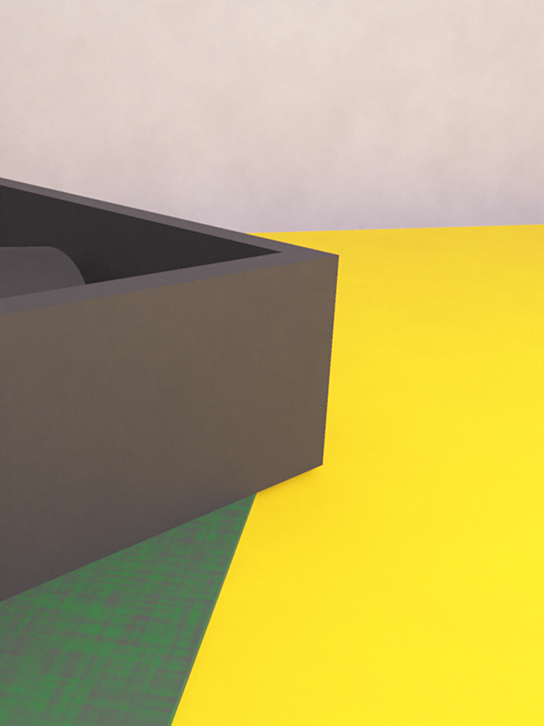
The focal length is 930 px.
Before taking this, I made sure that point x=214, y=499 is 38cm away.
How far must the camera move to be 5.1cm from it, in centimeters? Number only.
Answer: 32.9
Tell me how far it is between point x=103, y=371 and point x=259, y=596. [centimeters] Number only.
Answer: 9.7
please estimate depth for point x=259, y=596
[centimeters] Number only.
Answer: 33
